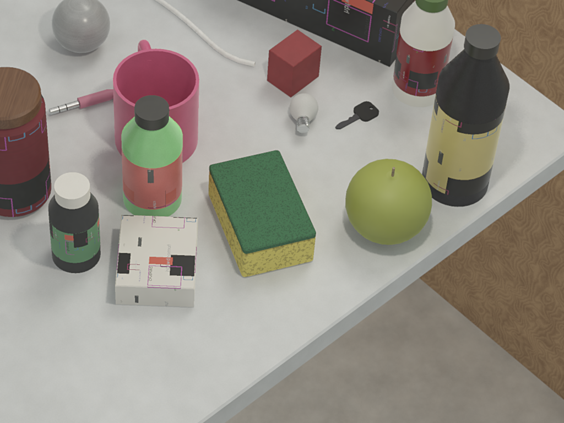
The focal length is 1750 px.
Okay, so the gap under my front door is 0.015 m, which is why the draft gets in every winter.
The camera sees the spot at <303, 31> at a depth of 1.75 m.
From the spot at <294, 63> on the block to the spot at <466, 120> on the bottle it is 0.21 m.
